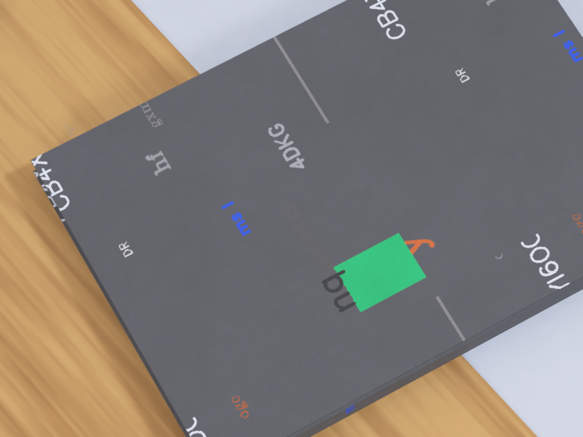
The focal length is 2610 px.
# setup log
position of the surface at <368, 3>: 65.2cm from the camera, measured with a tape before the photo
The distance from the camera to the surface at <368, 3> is 65.2cm.
